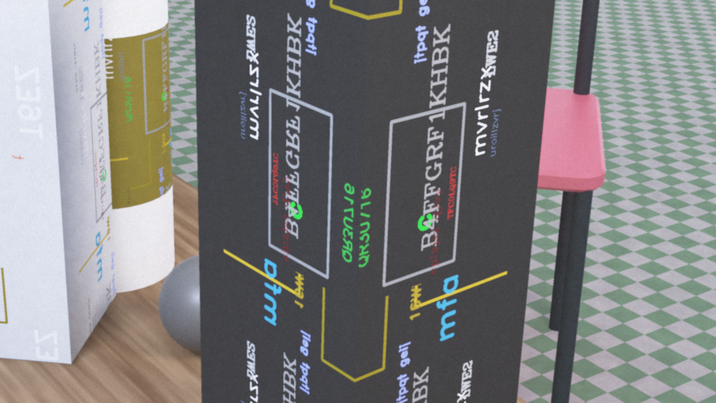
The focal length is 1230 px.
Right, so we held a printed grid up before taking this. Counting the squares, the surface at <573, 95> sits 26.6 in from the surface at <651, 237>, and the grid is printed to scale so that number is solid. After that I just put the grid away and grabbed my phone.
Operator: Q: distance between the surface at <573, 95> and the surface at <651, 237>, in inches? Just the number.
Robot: 26.6
